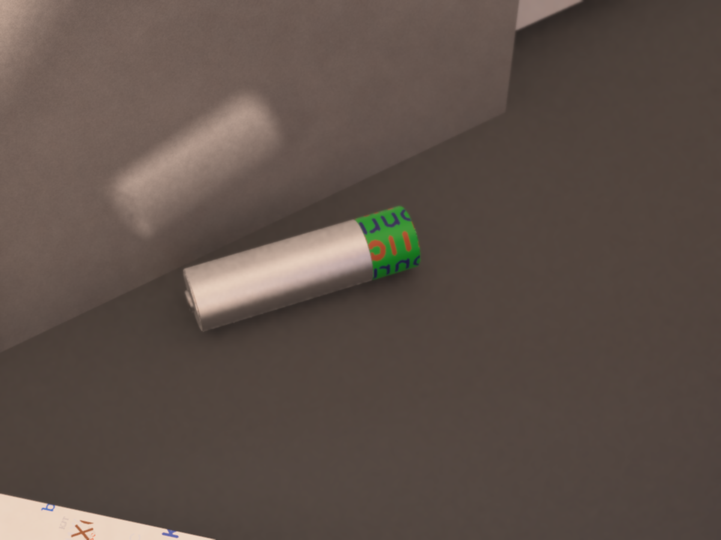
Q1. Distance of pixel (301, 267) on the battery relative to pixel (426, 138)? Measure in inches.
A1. roughly 2.8in

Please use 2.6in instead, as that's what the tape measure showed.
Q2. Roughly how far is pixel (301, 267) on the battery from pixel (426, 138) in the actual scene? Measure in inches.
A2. That's given as 2.6in.

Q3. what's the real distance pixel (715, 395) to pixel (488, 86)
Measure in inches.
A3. Straight line: 4.3in.

